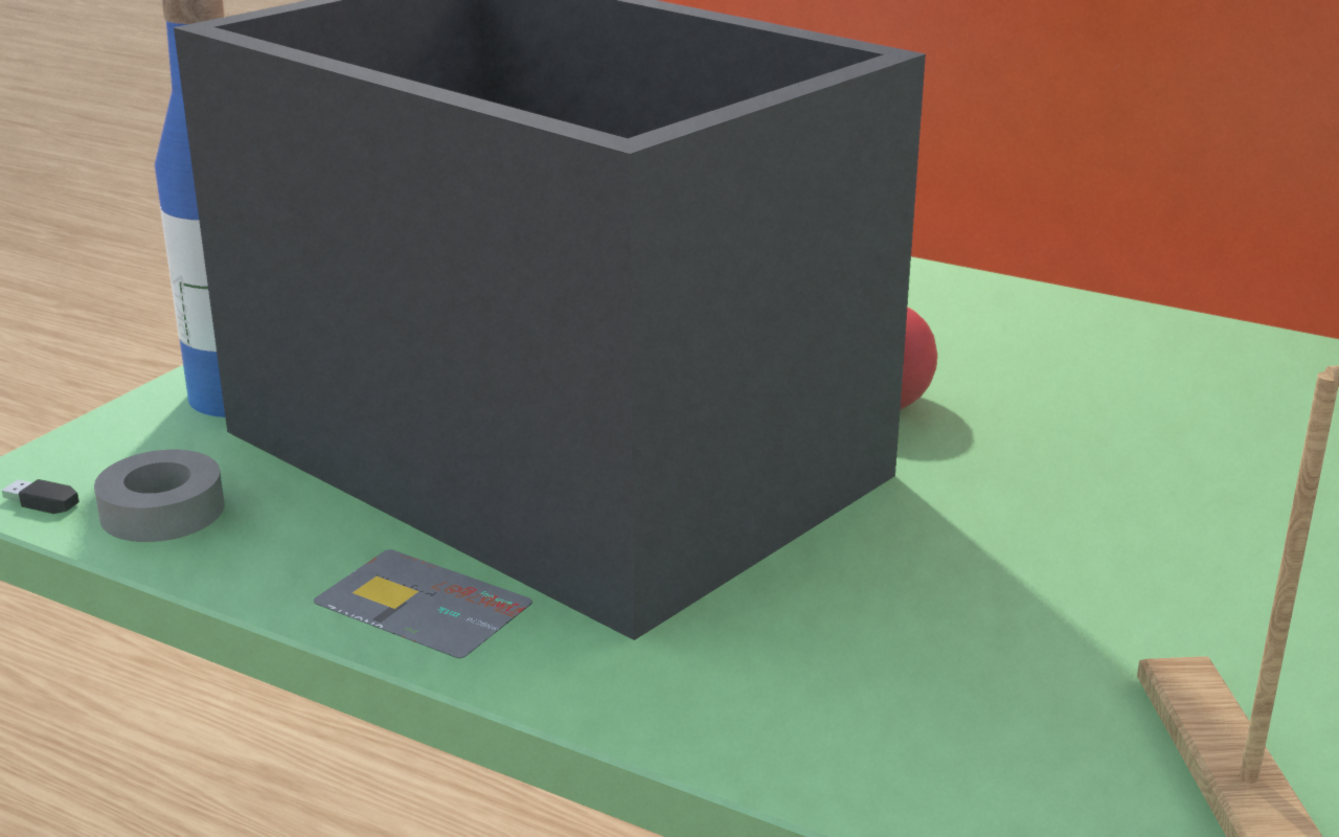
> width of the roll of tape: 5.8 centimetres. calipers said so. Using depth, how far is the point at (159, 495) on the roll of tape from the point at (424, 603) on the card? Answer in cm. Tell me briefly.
It comes to 15.1 centimetres.
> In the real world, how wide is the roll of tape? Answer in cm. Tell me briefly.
5.8 centimetres
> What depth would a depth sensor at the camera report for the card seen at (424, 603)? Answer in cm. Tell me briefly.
74.4 centimetres from the camera.
